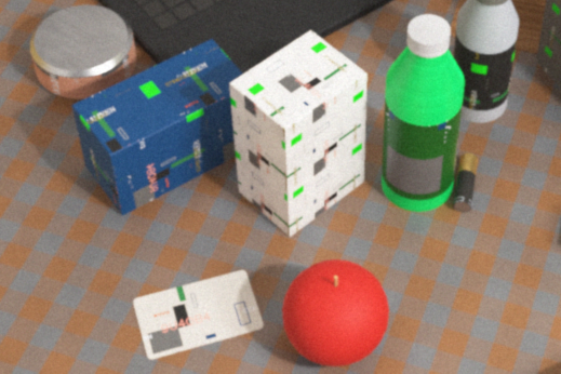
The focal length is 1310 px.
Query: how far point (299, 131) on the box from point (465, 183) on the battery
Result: 17 centimetres.
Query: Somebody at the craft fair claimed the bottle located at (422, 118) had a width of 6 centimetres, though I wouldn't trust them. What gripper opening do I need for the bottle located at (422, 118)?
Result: 5 centimetres.
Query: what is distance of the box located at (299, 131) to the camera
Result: 94 centimetres.
